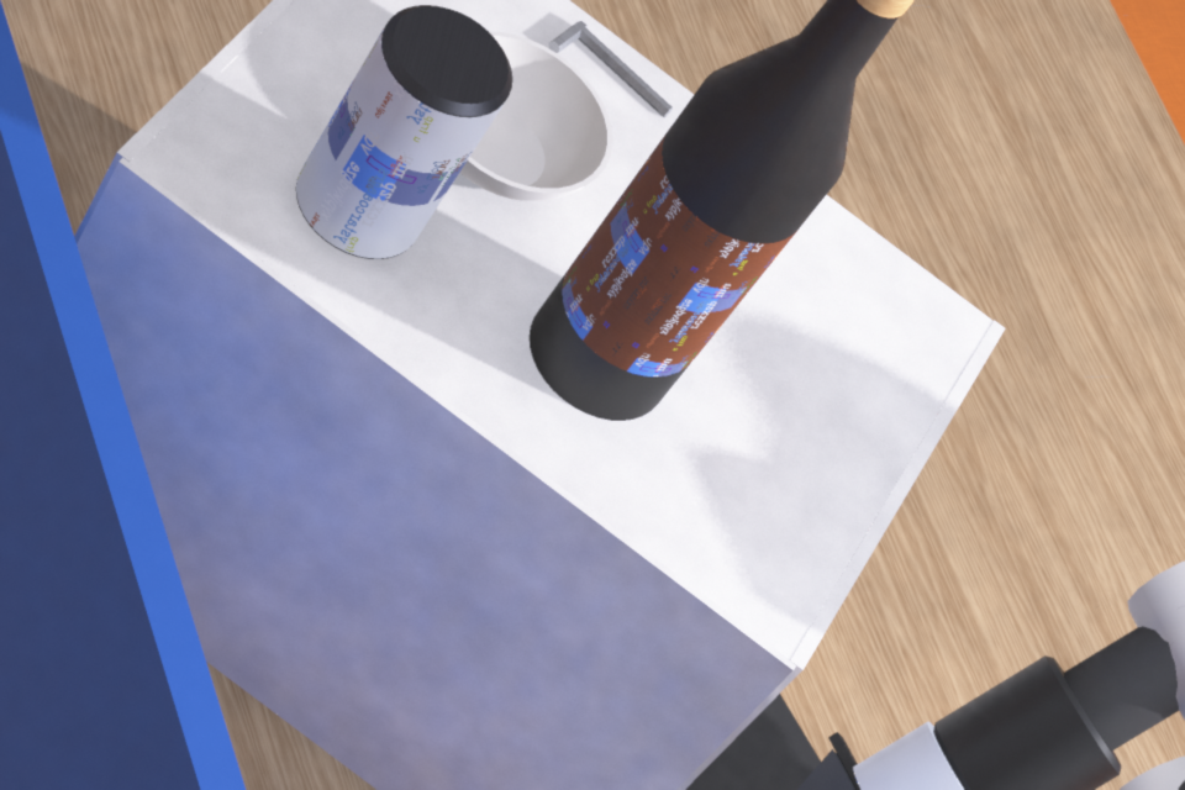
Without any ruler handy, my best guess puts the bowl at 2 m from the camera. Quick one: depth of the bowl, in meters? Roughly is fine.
~1.6 m
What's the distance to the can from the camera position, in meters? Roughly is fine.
~1.4 m
